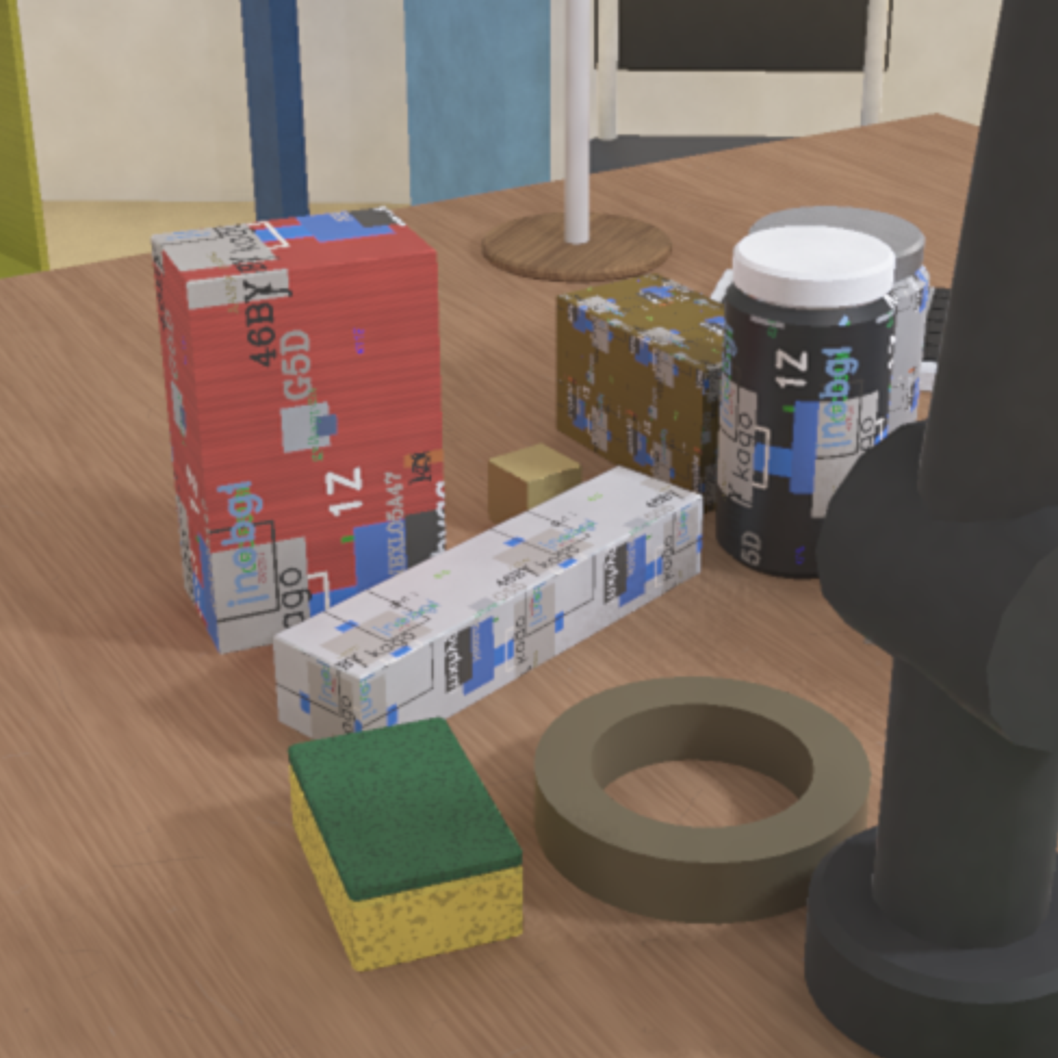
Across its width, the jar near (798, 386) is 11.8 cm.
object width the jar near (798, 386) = 11.8 cm
